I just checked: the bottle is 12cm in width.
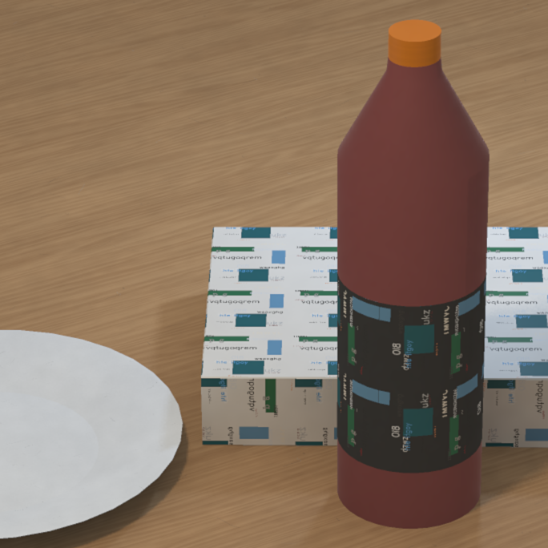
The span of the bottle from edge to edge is 12cm.
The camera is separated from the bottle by 266cm.
